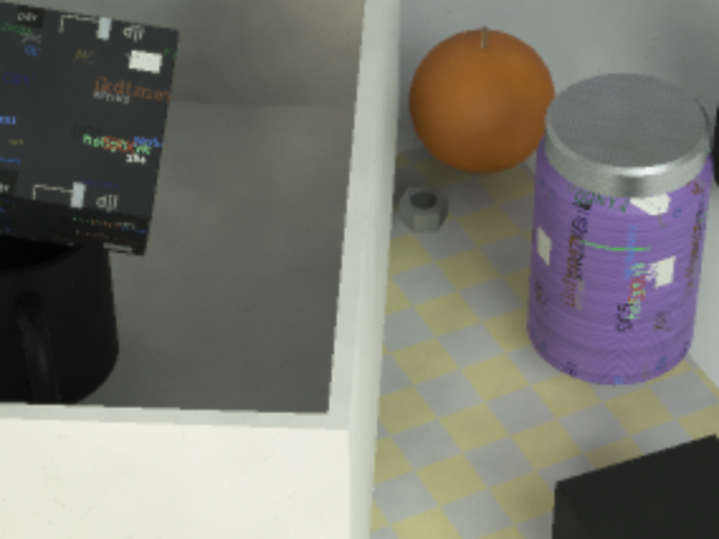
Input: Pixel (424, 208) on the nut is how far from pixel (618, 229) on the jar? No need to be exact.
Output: about 0.16 metres
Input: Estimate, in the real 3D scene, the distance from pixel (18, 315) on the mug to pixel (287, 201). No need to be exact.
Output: about 0.18 metres
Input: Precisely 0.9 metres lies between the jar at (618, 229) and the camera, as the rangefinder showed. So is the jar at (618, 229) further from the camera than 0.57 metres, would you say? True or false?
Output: true
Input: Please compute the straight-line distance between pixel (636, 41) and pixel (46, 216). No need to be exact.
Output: about 0.38 metres
